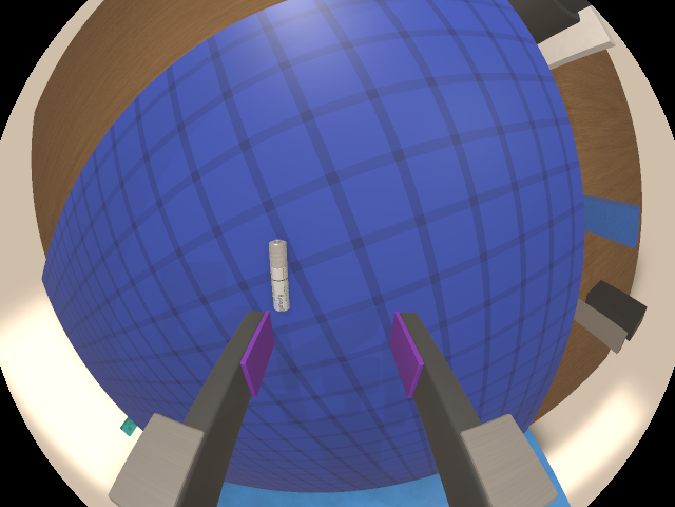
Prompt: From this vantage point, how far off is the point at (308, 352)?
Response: approximately 6.1 inches

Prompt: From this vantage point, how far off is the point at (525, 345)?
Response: approximately 6.3 inches

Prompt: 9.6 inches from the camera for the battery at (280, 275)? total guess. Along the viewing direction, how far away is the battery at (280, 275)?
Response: approximately 5 inches

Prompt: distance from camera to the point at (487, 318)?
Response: approximately 5.8 inches

